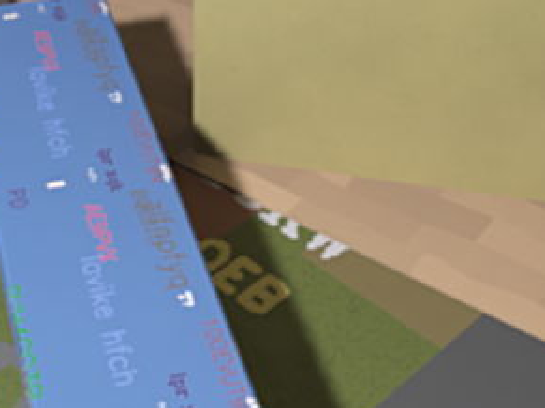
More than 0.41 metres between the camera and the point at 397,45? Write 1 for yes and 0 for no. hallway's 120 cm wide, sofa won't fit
0
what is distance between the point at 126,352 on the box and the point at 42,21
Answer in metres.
The vector from the point at 126,352 on the box to the point at 42,21 has a length of 0.124 metres.
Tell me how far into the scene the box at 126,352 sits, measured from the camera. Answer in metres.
The z-distance from the camera to the box at 126,352 is 0.254 metres.
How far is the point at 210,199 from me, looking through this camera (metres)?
The camera sees the point at 210,199 at a depth of 0.344 metres.
